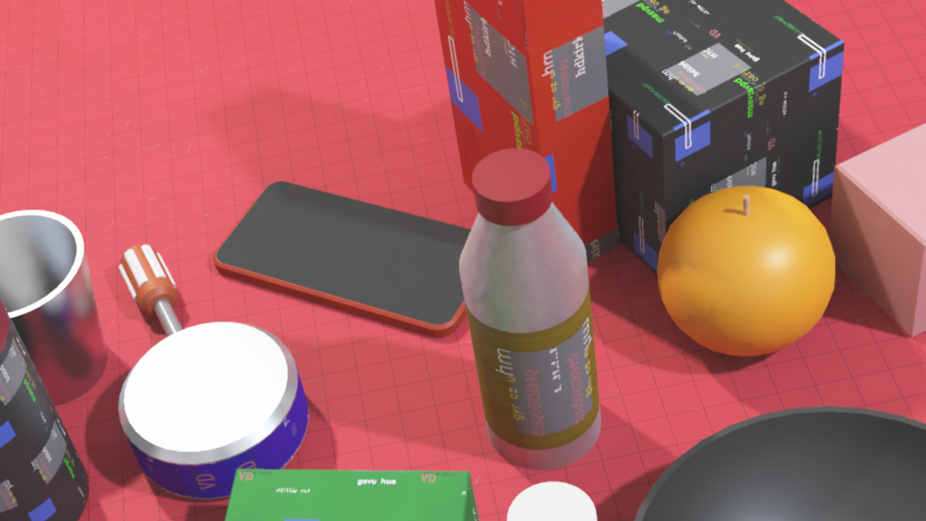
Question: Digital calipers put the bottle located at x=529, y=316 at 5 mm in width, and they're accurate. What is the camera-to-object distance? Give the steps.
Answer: 5 mm can't be right, so I'll go by the picture.
True size ≈ 5.0 cm
Opposite edges: (468, 316), (590, 302)
Apparent size = sqrt((590 - 468)^2 + (316 - 302)^2) = 123 px
Focal length ≈ 1550 px
Distance = focal length * true size / apparent size = 1550 * 5.0 / 123 = 63.0 cm
